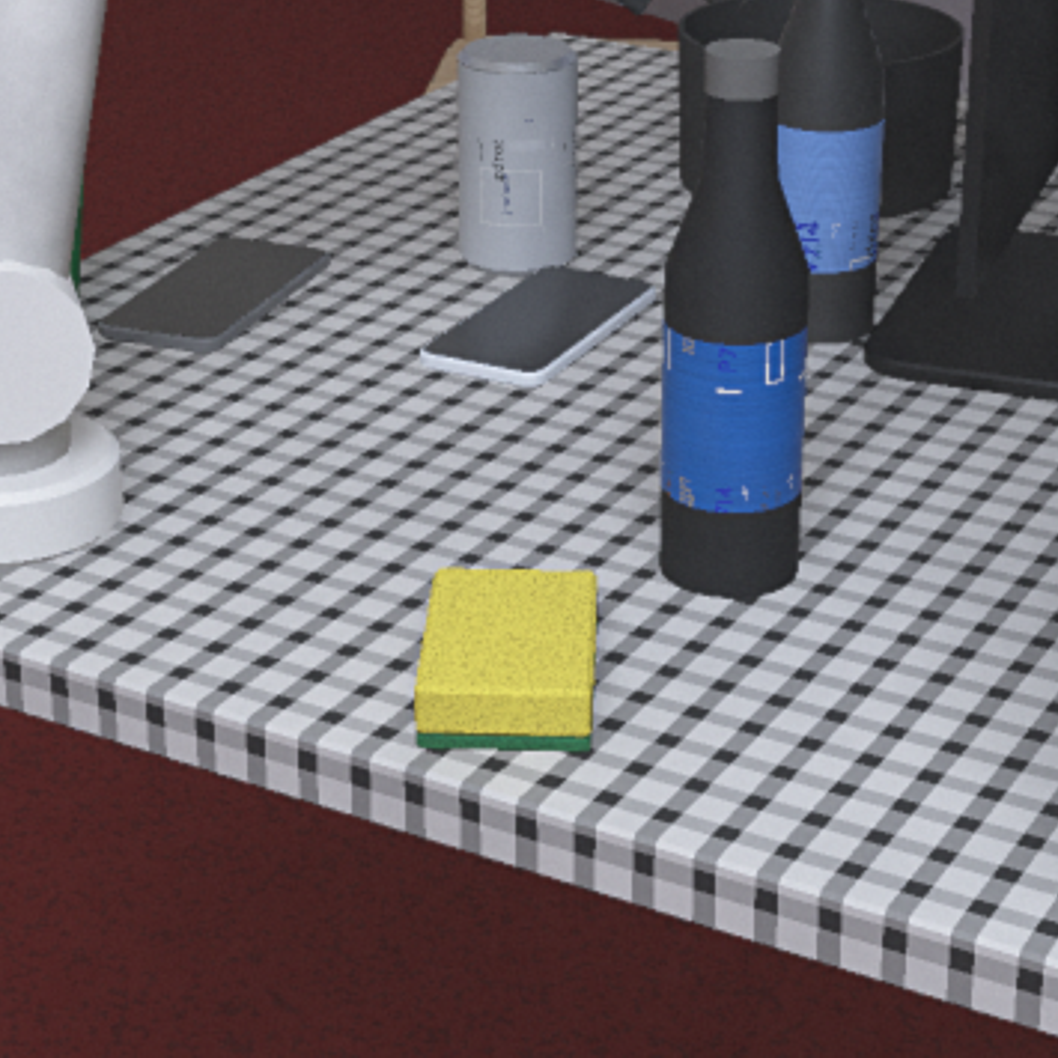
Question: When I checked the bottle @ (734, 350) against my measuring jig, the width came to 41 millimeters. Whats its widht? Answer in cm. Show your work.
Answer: True size ≈ 4.1 cm (as stated)
So the width is 4.1 cm.
